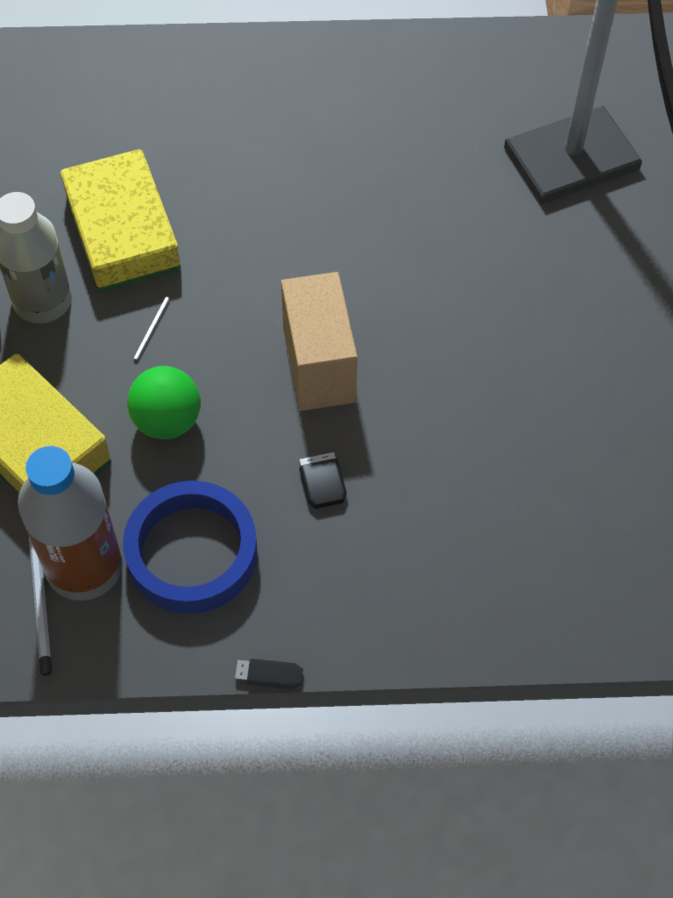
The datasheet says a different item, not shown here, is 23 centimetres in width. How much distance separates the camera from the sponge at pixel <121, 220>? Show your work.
Physical span ~ 7.3 cm
Edges: (79, 234), (162, 206)
Span in the image = sqrt((162 - 79)**2 + (234 - 206)**2) = 88 px
Focal length ~ 1430 px
Depth = focal length * physical span / span in the image = 1430 * 7.3 / 88 = 118.6 cm
